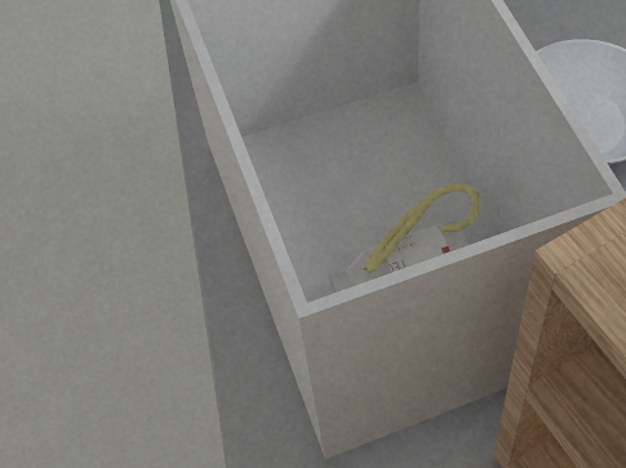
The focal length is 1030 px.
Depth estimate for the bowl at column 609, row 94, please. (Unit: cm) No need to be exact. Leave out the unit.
88
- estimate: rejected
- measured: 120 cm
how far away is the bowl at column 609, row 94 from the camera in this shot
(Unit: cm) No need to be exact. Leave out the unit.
120
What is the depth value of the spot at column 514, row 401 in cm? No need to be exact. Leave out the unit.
86
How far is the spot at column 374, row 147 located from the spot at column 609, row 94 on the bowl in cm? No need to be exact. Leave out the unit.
29
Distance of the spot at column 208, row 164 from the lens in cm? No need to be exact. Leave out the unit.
120
